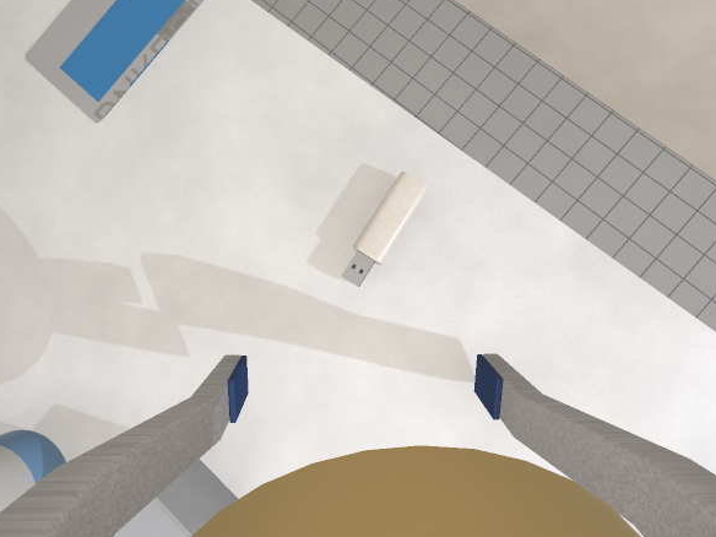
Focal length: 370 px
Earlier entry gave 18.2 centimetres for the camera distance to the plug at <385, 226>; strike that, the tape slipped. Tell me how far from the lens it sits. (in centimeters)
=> 14.4 centimetres
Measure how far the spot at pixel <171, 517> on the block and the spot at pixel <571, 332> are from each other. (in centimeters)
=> 15.7 centimetres
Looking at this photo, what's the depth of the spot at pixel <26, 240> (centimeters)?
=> 16.8 centimetres
